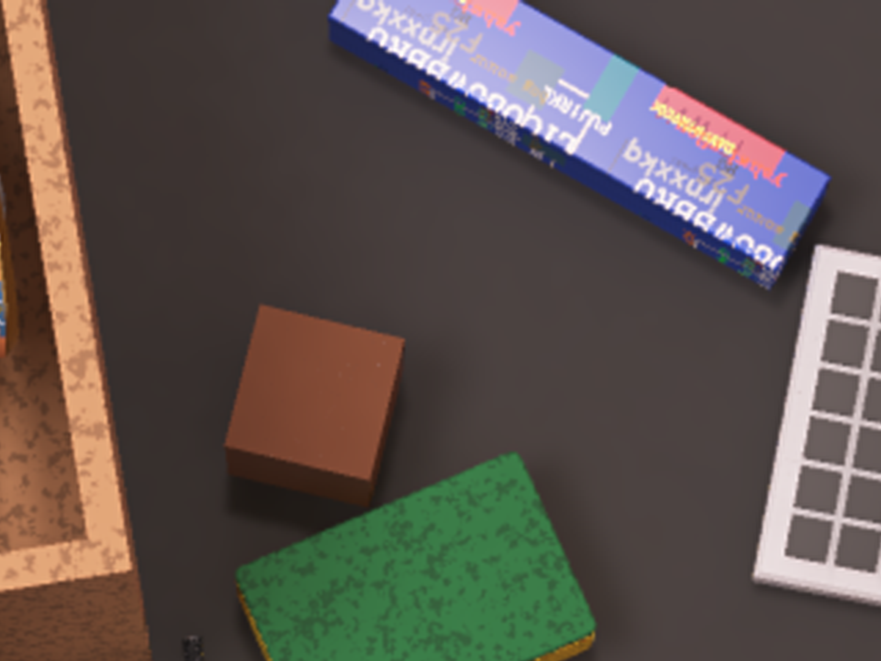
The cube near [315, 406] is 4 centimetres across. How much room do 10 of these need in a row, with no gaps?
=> That comes to 40 centimetres.
